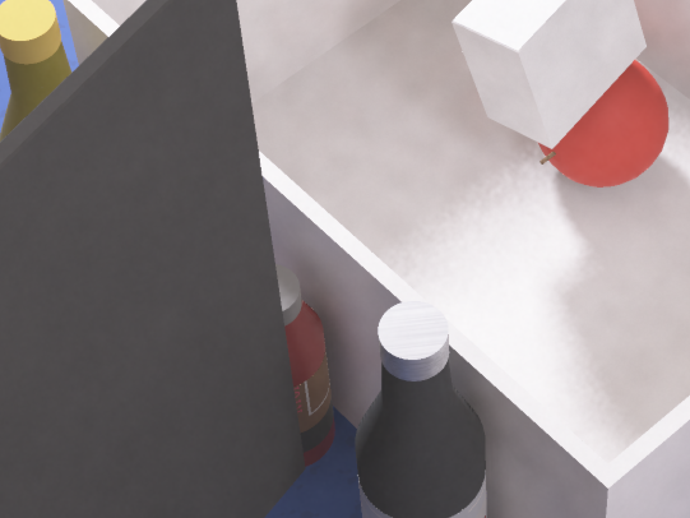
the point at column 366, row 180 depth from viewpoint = 125.8 cm
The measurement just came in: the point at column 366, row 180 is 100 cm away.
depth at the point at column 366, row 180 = 100 cm
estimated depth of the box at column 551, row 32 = 89.2 cm
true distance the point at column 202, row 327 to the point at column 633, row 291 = 30 cm
